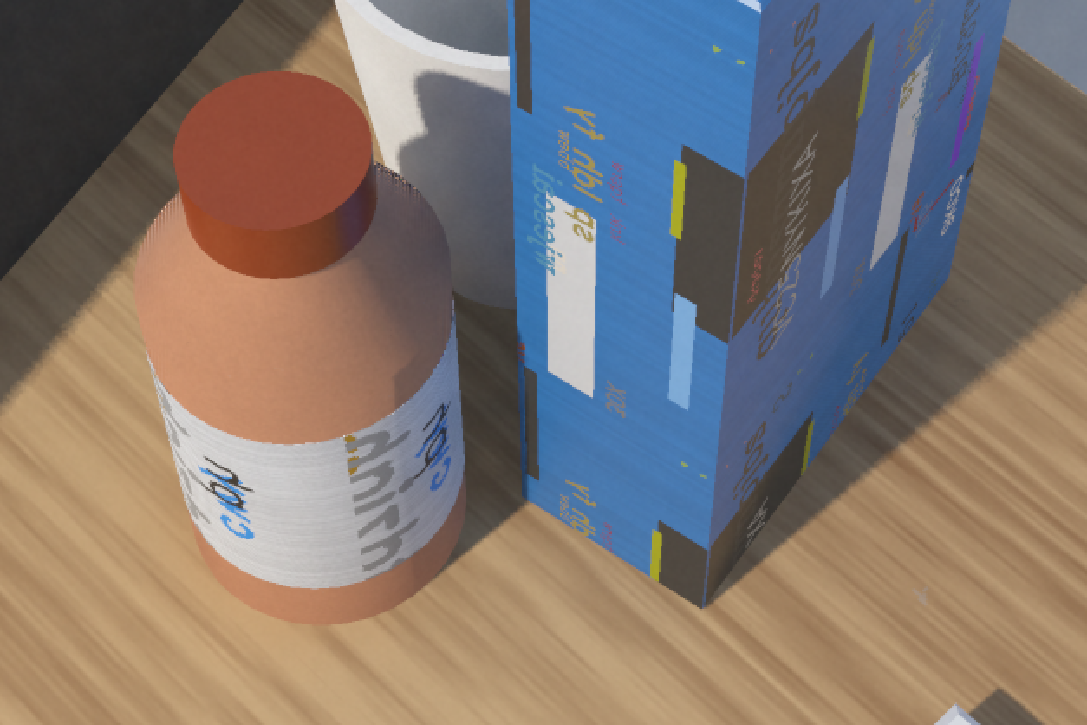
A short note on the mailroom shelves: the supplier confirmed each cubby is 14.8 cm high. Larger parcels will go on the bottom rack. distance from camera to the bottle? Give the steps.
Physical size ≈ 4.9 cm
Endpoints: (155, 382), (452, 312)
Apparent size = √((452 - 155)² + (382 - 312)²) = 305 px
Focal length ≈ 2510 px
Distance from the camera = focal length · physical size / apparent size = 2510 · 4.9 / 305 = 40.3 cm
